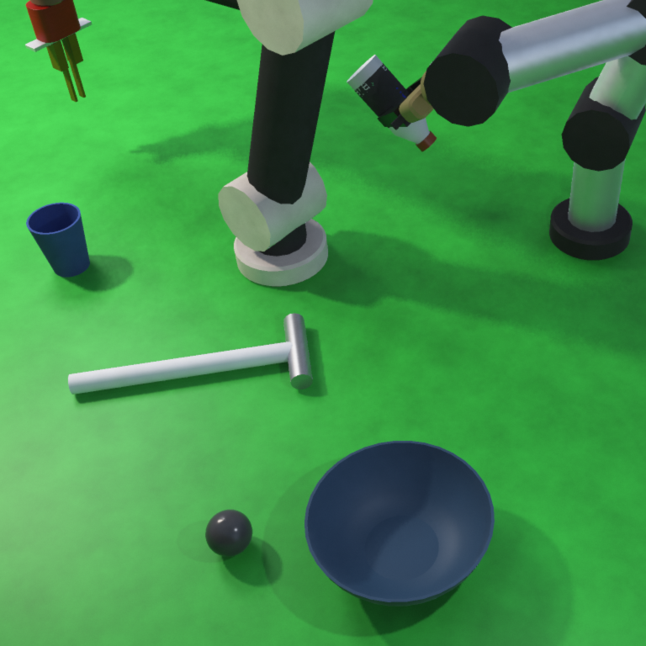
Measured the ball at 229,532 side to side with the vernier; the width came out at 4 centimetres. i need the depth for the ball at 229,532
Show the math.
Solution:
Real size = 4.0 cm (from the question)
Endpoints: (205, 532), (251, 532)
Apparent size = 251 - 205 = 46 px
Focal length ≈ 900 px
Depth = focal length * real size / apparent size = 900 * 4.0 / 46 = 78.3 cm
